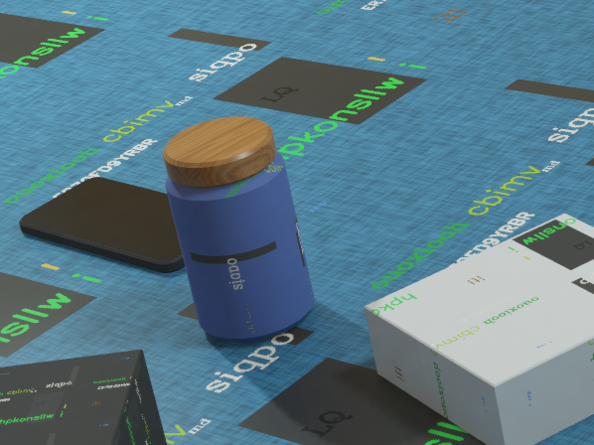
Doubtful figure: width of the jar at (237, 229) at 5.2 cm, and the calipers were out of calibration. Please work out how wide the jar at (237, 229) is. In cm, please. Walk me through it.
Depth ≈ 126.7 cm
Endpoints: (179, 242), (296, 216)
Apparent size = √((296 - 179)² + (242 - 216)²) = 120 px
Focal length ≈ 2370 px
Actual size = depth × apparent size / focal length = 126.7 × 120 / 2370 = 6.4 cm
